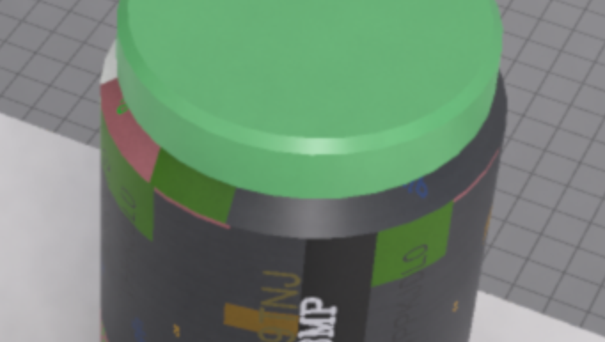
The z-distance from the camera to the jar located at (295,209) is 42 cm.
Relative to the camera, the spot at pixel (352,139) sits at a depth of 41 cm.
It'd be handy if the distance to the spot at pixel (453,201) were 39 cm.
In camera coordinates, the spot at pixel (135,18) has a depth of 43 cm.
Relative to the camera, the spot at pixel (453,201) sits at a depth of 43 cm.
